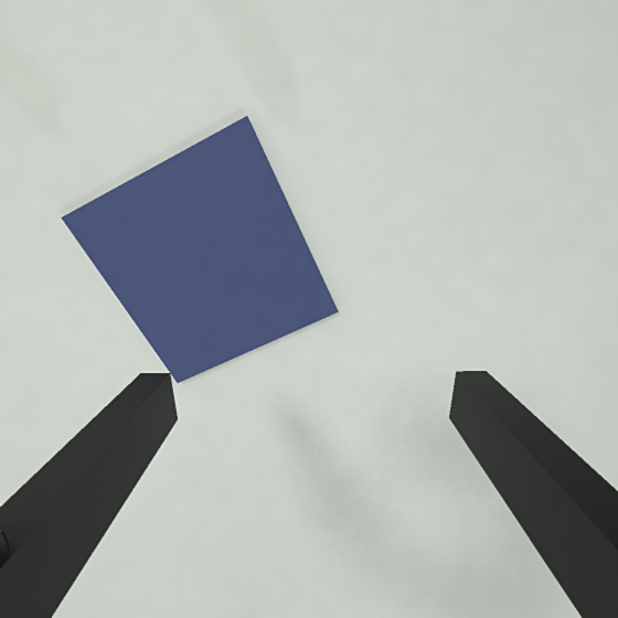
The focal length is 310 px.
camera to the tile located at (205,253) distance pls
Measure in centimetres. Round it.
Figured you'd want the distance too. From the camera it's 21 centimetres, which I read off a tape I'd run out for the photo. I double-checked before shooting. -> 21 centimetres
